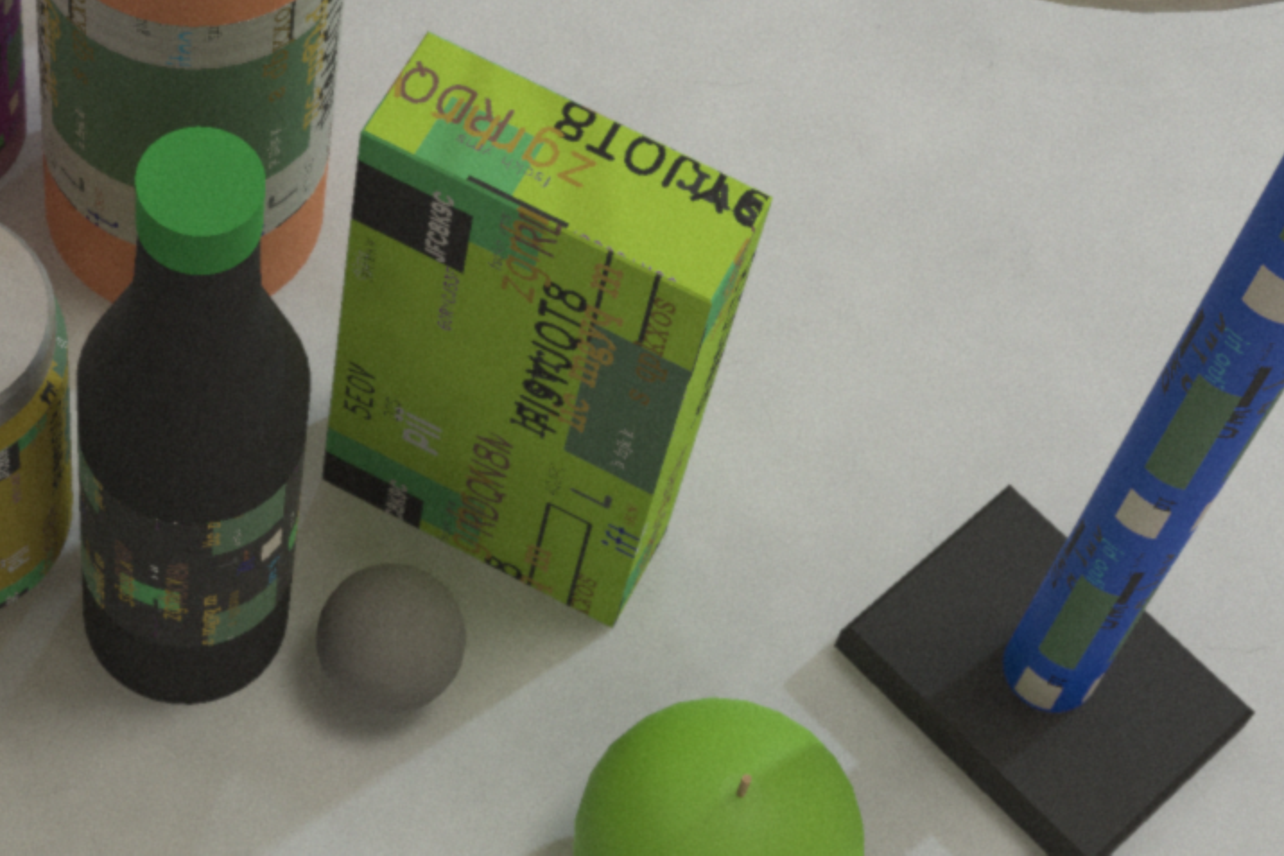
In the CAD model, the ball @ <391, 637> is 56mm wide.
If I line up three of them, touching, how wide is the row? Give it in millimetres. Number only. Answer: 168
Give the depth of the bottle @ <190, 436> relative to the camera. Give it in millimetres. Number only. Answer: 1058
